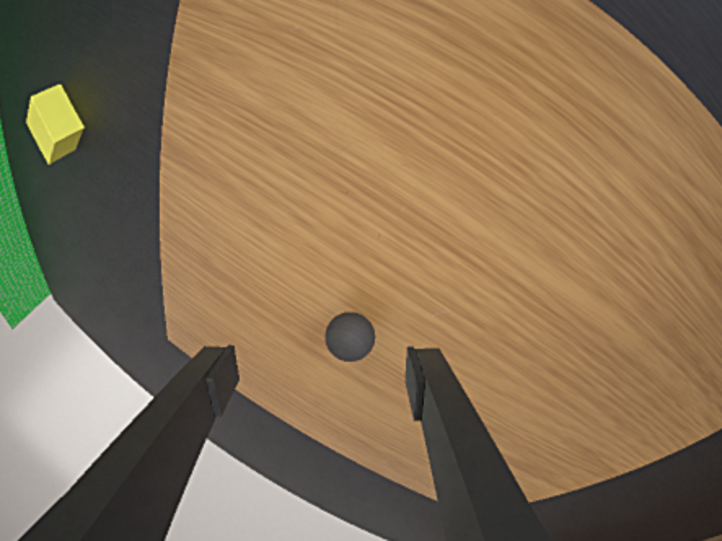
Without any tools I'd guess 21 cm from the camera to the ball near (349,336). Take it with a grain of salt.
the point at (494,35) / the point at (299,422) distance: 35.1 cm
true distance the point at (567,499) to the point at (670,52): 35.8 cm
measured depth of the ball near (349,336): 18.2 cm
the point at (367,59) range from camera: 11.7 cm
